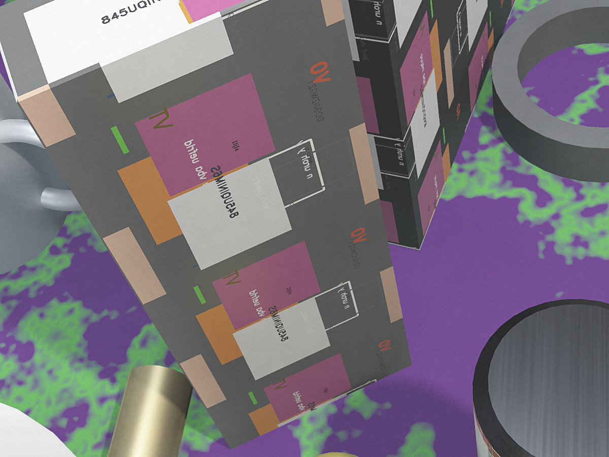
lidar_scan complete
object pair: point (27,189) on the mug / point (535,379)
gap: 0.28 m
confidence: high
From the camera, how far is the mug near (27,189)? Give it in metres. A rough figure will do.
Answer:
0.44 m
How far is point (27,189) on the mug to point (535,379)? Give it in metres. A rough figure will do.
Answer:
0.28 m
